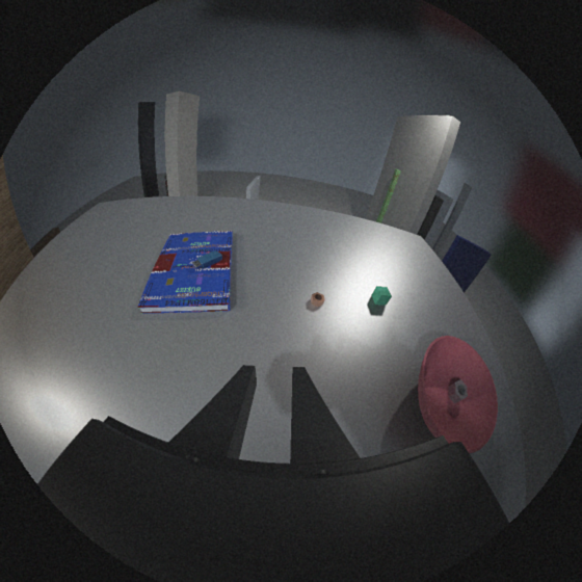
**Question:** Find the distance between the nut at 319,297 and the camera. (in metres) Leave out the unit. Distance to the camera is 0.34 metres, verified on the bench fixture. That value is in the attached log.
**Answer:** 0.34

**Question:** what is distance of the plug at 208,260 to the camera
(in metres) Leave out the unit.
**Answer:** 0.331

